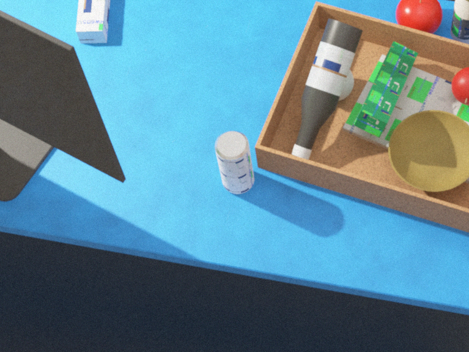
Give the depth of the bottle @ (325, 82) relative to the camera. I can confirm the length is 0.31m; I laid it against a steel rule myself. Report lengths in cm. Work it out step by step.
Real size = 31.0 cm (from the question)
Endpoints: (299, 157), (345, 24)
Size in pixels = √((345 - 299)² + (157 - 24)²) = 141 px
Focal length ≈ 1140 px
Distance = focal length × real size / size in pixels = 1140 × 31.0 / 141 = 250.6 cm
